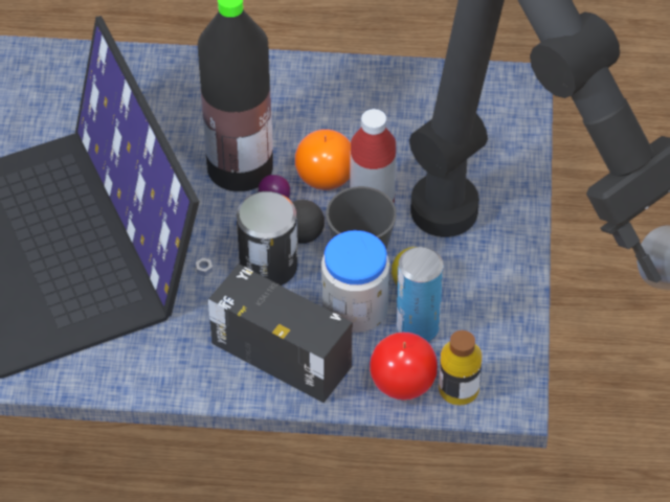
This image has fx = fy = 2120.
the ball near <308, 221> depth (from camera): 8.8 feet
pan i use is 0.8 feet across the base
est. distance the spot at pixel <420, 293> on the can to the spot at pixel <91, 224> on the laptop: 1.5 feet
